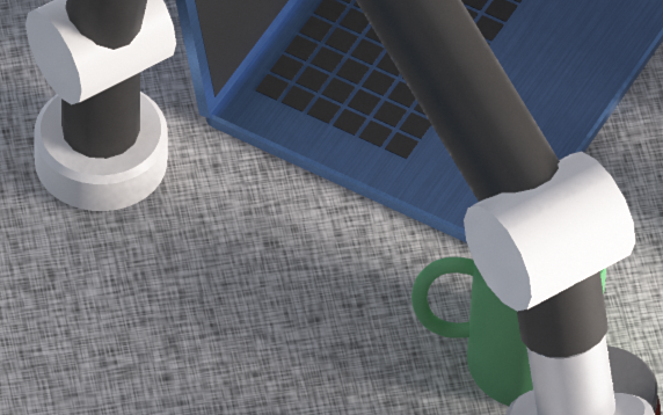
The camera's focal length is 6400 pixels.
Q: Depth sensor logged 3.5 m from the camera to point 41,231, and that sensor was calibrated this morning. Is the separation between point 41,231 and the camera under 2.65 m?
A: no
